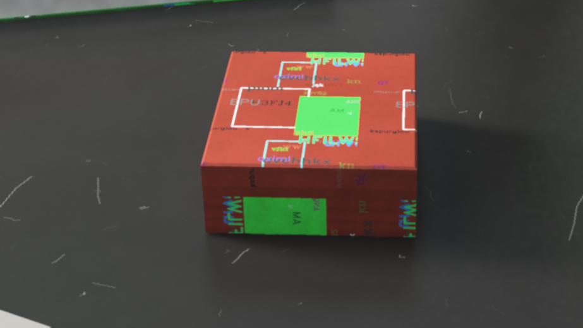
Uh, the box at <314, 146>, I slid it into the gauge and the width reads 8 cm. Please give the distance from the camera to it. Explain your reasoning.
Physical size = 8.0 cm (as stated)
Edges: (207, 142), (416, 145)
Size in the image = √((416 - 207)² + (145 - 142)²) = 209 px
Focal length ≈ 1290 px
Depth = focal length × physical size / size in the image = 1290 × 8.0 / 209 = 49.4 cm
